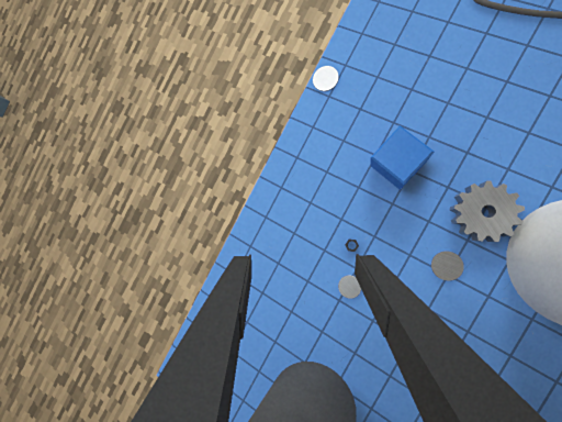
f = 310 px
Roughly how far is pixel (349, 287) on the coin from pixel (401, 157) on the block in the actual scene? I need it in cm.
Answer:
10.8 centimetres
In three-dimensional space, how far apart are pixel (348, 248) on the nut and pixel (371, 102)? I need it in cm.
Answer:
12.3 centimetres
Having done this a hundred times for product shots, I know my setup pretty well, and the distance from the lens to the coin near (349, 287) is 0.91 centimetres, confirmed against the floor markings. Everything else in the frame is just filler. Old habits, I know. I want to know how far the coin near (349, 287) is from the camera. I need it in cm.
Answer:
That 0.91 centimetres doesn't fit this picture. I'd estimate 24.8 centimetres.
